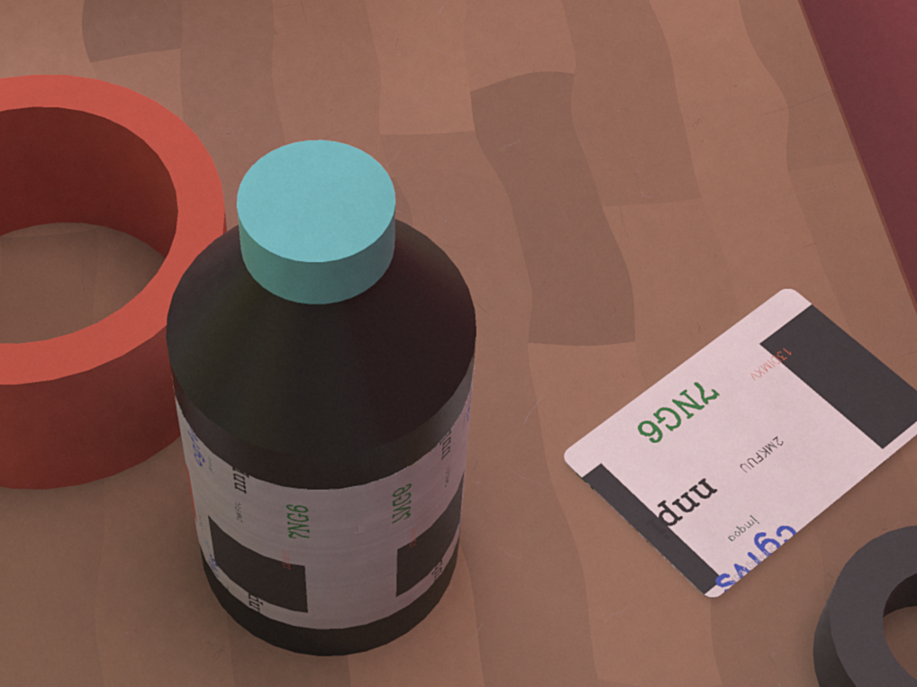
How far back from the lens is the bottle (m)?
I'd estimate 0.343 meters.
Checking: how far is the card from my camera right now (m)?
It's 0.454 meters away.
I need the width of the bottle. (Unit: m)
Close to 0.062 meters.
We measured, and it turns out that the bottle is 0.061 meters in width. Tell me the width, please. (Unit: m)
The answer is 0.061 meters.
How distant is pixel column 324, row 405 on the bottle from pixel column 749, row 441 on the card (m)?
0.152 meters
